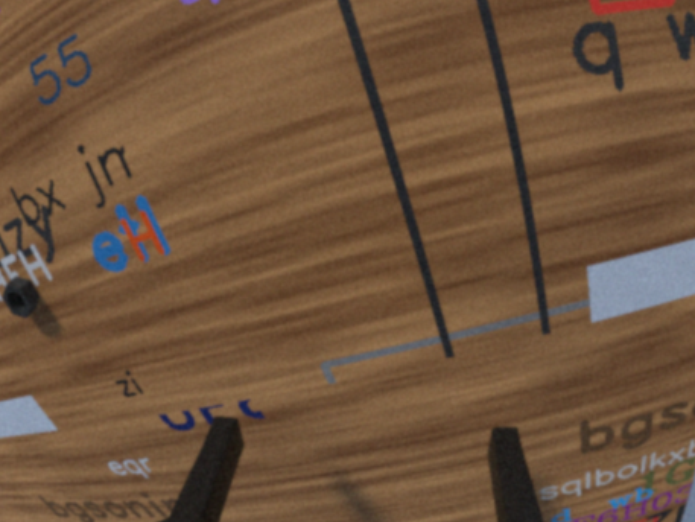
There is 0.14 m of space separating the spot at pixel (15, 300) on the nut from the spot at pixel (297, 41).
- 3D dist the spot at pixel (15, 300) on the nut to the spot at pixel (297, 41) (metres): 0.14
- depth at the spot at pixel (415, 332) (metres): 0.155
